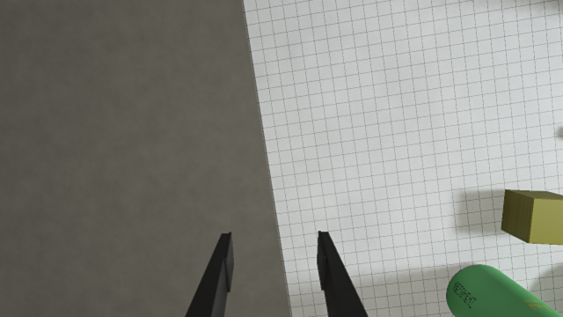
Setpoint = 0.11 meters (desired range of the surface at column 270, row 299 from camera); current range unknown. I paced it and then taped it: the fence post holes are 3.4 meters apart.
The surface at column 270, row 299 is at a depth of 1.114 meters.
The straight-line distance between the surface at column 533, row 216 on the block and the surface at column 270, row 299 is 0.997 meters.
